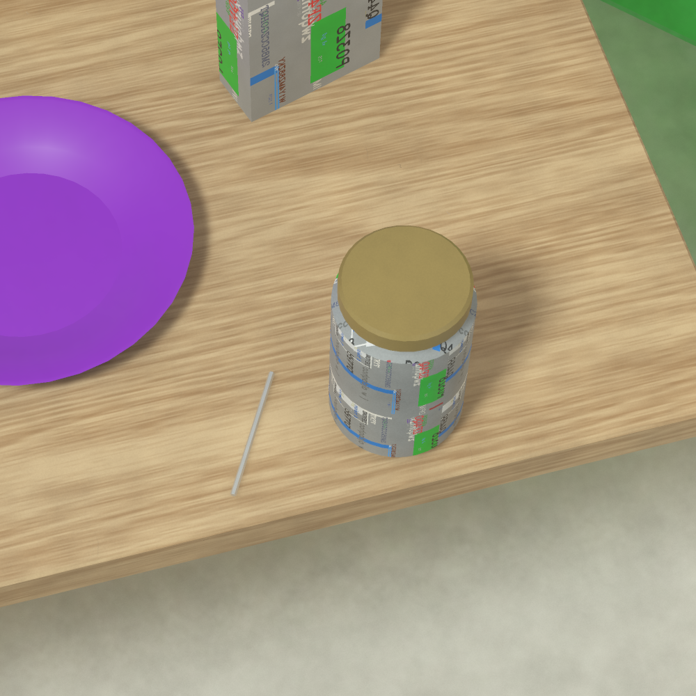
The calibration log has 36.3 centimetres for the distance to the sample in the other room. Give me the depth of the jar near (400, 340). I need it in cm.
106.4 centimetres

